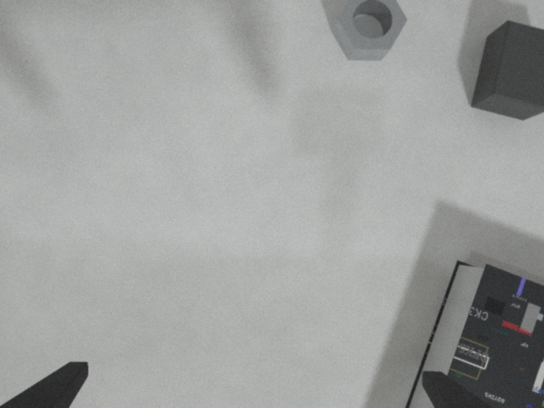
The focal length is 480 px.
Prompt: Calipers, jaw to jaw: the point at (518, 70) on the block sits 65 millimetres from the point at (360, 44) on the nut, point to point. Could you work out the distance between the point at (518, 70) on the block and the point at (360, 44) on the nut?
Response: 65 millimetres.

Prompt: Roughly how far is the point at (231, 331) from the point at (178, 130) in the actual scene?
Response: ~91 millimetres.

